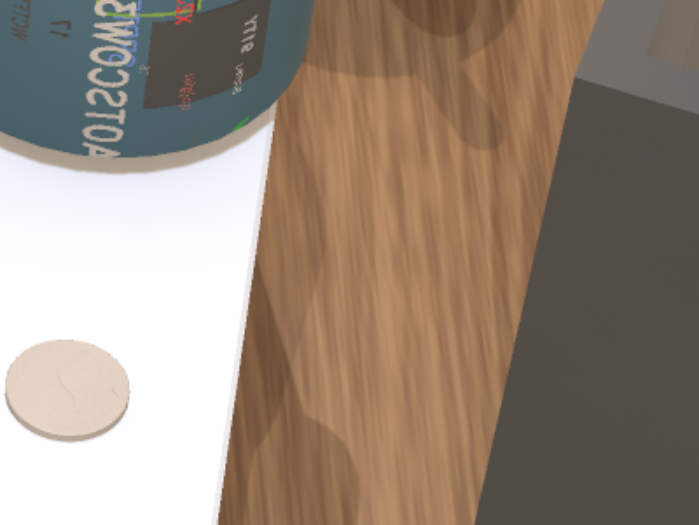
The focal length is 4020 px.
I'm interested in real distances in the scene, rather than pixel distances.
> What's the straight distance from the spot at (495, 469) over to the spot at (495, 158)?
about 22.8 cm
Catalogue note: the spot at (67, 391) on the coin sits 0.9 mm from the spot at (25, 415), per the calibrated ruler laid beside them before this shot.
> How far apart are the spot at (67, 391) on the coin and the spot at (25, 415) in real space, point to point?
0.9 mm can't be right. It looks like about 0.9 cm.
